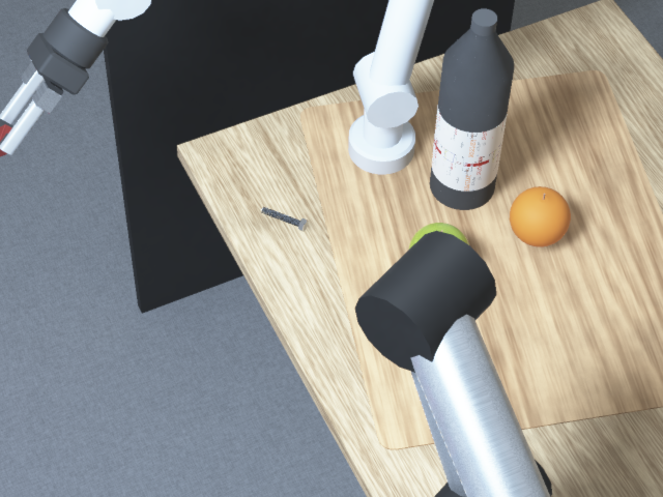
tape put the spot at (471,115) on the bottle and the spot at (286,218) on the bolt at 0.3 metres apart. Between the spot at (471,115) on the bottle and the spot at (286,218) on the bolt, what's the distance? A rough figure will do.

0.3 metres, as you mentioned.

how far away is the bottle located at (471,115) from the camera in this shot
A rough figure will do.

The depth is 2 metres.

